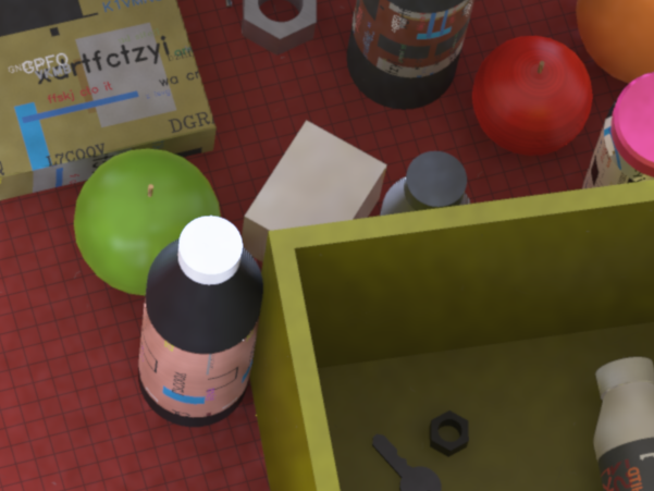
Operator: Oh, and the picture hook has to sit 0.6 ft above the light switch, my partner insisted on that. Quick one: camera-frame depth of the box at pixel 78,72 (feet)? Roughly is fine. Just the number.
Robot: 7
